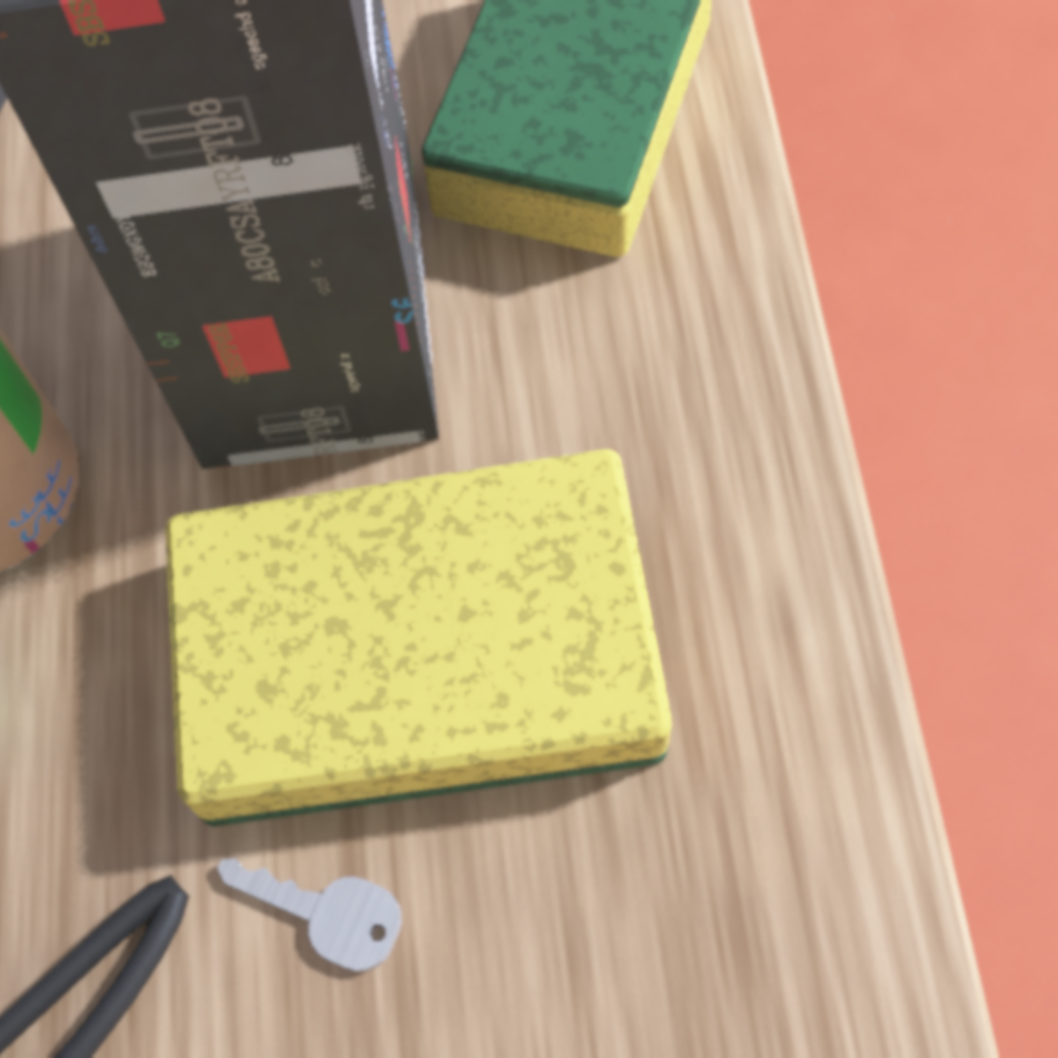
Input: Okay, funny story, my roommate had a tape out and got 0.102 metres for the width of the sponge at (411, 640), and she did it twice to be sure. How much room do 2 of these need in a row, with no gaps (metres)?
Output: 0.204 metres
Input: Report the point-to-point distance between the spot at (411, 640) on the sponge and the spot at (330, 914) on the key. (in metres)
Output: 0.089 metres
